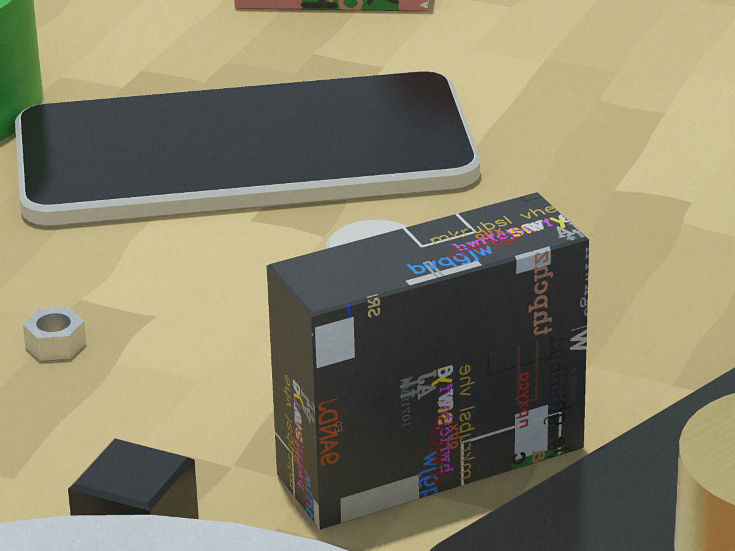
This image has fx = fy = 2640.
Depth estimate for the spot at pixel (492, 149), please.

Depth: 897 millimetres.

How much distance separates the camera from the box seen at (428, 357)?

Depth: 706 millimetres.

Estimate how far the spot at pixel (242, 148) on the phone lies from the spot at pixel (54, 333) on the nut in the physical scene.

They're about 124 millimetres apart.

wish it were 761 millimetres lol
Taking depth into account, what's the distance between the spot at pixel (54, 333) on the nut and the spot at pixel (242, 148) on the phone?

Estimated: 124 millimetres.

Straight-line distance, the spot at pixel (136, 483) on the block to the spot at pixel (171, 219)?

approx 181 millimetres

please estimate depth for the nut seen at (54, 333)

About 790 millimetres.

